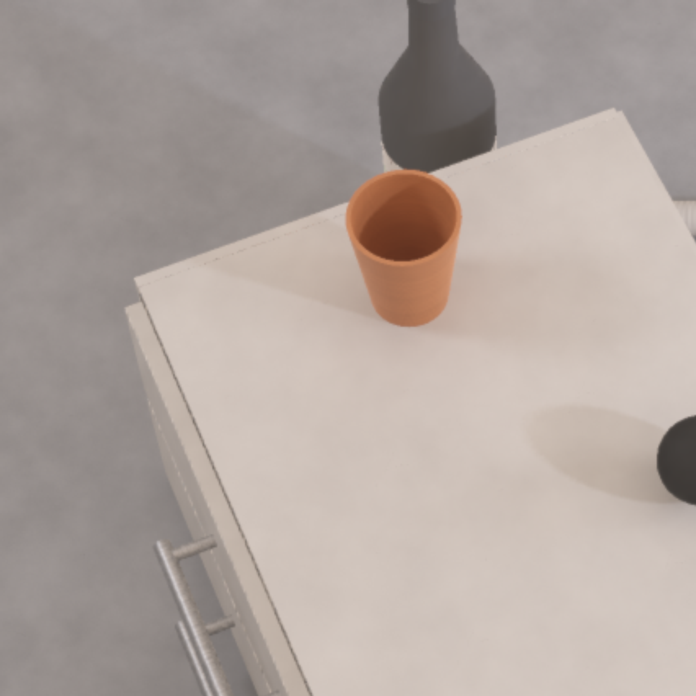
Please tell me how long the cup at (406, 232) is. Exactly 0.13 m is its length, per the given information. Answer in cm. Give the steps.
Actual size = 13.0 cm, as given
Answer: 13.0 cm
